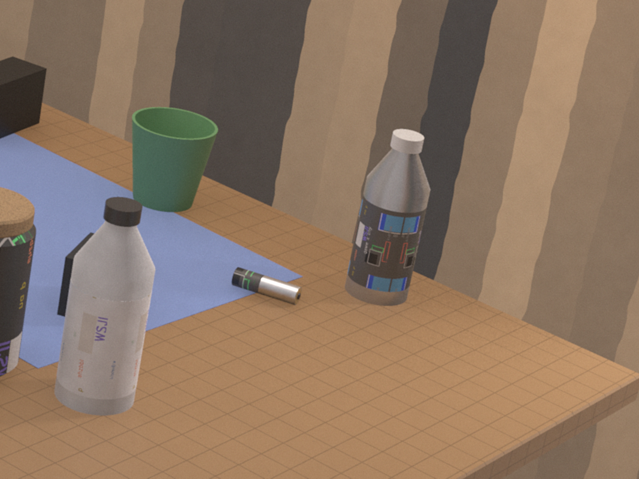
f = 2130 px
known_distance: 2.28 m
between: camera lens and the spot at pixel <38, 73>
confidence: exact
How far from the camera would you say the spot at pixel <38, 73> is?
2.28 m.
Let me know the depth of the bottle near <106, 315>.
1.7 m.
